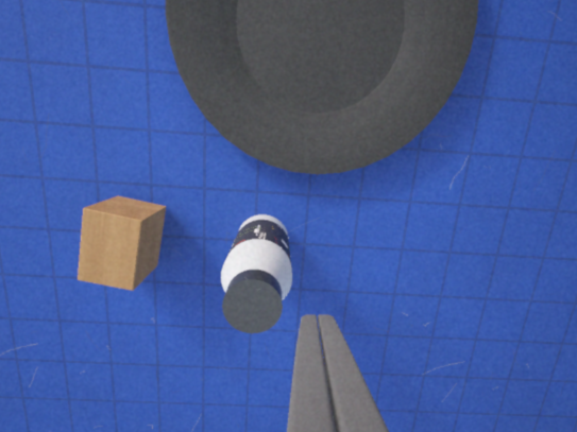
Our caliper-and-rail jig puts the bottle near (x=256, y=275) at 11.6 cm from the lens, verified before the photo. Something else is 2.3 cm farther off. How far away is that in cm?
13.9
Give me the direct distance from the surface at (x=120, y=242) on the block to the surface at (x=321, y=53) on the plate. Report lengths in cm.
14.4
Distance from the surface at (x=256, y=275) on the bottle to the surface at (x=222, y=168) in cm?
8.8
